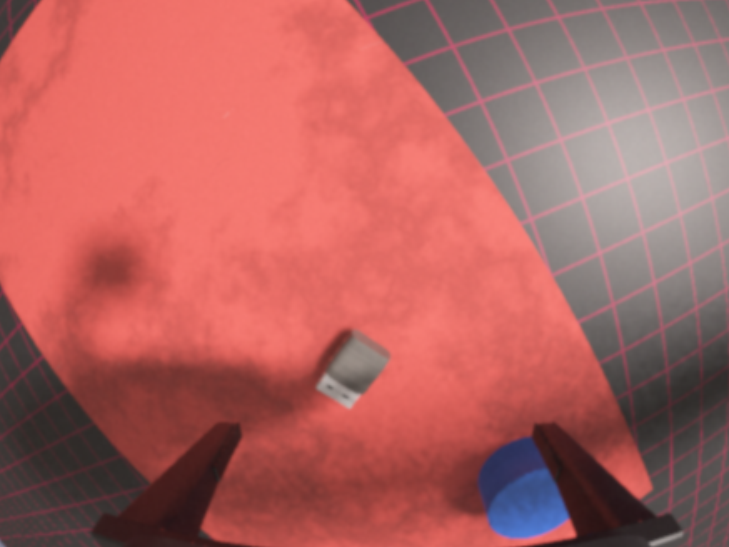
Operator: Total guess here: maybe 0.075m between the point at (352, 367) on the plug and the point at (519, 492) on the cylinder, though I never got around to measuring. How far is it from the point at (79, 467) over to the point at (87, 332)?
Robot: 0.118m.
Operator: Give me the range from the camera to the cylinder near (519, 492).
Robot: 0.143m.
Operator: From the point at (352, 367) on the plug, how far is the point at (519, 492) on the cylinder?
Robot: 0.096m.
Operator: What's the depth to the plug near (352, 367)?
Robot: 0.152m.
